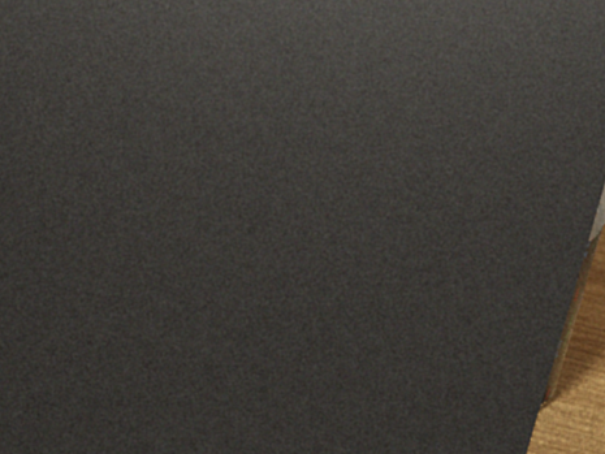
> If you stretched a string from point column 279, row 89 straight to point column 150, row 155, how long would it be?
0.06 metres
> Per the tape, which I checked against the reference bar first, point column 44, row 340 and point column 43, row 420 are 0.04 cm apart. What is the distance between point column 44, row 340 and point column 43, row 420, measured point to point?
Roughly 0.04 metres. The 0.04 cm figure must have the wrong number or unit.
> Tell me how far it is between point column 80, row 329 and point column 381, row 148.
0.15 metres
